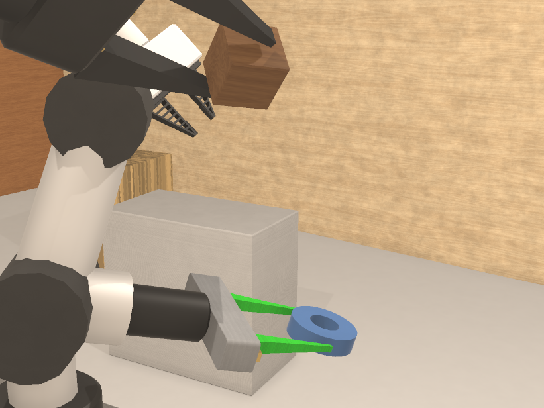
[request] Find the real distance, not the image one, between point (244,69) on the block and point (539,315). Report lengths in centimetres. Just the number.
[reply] 281.5
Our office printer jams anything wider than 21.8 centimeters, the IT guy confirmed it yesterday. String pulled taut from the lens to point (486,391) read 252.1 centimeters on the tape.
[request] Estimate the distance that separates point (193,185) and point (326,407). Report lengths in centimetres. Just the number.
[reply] 255.7
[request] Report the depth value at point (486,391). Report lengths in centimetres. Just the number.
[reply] 252.1
